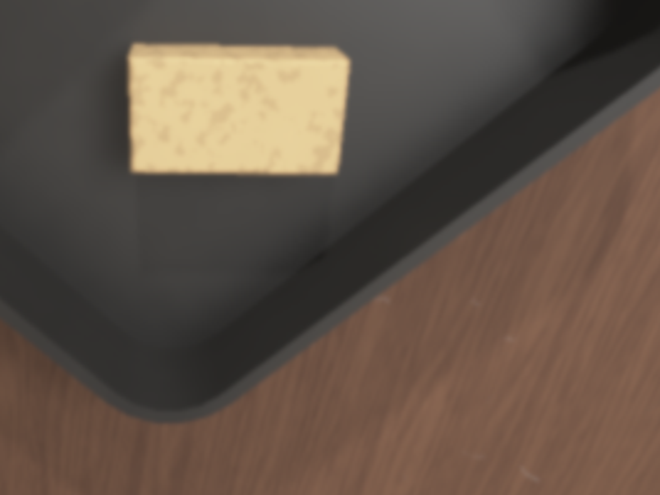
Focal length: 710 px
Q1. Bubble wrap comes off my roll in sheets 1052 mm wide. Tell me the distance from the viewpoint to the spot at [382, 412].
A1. 307 mm

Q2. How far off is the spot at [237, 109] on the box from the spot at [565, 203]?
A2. 132 mm

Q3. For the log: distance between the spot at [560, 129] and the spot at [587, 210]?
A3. 66 mm

